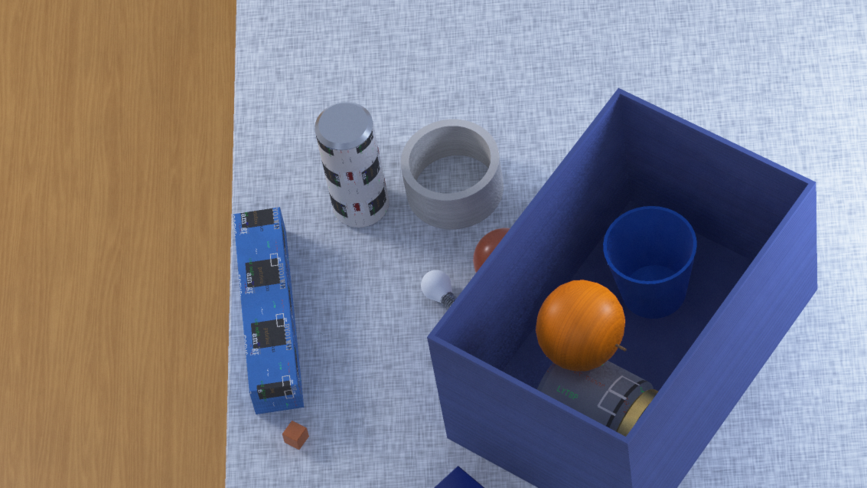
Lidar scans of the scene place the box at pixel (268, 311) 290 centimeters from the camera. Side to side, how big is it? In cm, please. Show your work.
Depth = 290.0 cm (your figure)
Edges: (241, 313), (293, 308)
Span in the image = √((293 - 241)² + (313 - 308)²) = 52 px
Focal length ≈ 3210 px
Physical span = depth × span in the image / focal length = 290.0 × 52 / 3210 = 4.7 cm
